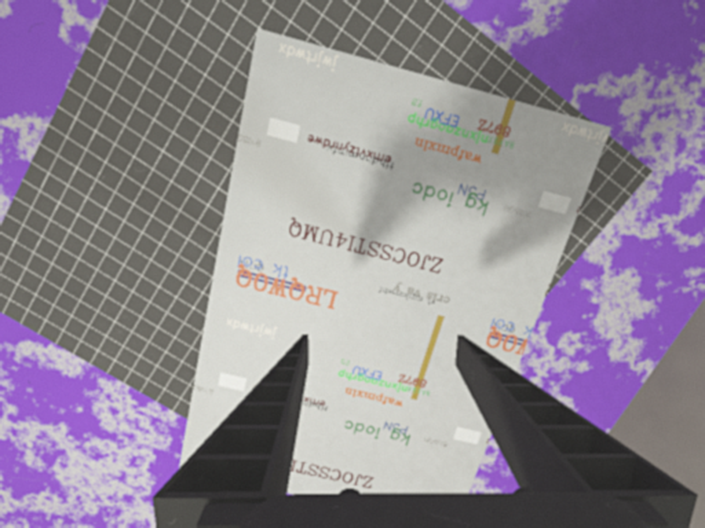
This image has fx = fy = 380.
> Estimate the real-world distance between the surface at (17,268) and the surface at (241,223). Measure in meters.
0.148 meters
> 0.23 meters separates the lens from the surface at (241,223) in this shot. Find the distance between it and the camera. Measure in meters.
0.23 meters
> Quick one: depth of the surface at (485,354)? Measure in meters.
0.152 meters
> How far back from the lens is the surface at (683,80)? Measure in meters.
0.212 meters
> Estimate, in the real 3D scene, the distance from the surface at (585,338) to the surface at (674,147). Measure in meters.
0.126 meters
